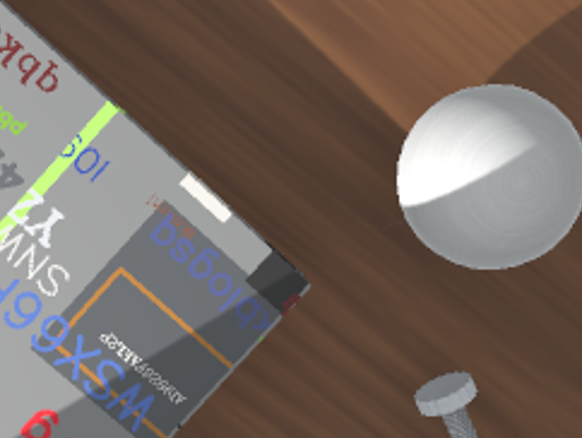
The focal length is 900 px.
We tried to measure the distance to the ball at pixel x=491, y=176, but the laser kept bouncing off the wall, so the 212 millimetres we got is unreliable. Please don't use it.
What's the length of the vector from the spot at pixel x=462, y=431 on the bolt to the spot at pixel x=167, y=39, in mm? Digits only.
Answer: 115
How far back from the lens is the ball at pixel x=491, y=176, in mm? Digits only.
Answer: 179
